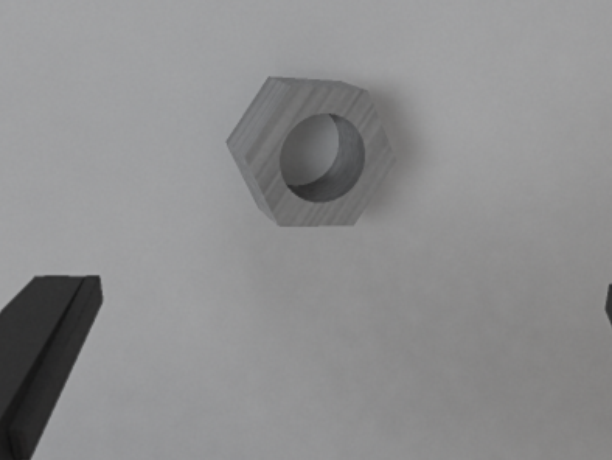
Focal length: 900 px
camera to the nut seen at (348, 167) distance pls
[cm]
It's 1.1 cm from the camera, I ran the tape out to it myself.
Roughly 17.2 cm. The 1.1 cm figure must have the wrong number or unit.
